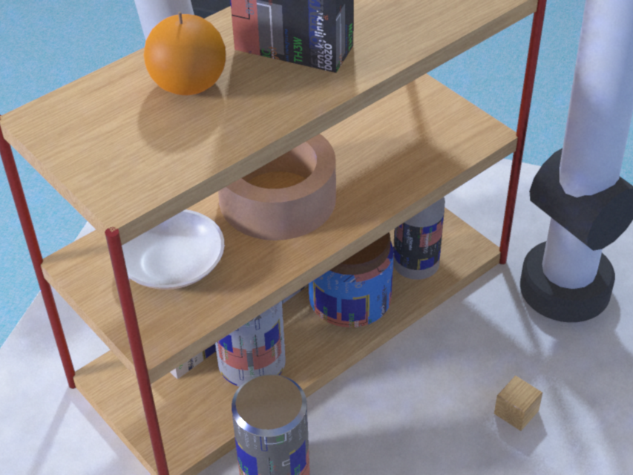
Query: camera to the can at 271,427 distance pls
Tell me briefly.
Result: 94.2 cm or so.
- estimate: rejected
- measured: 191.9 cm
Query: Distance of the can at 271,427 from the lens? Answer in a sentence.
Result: The camera is 191.9 cm from the can at 271,427.
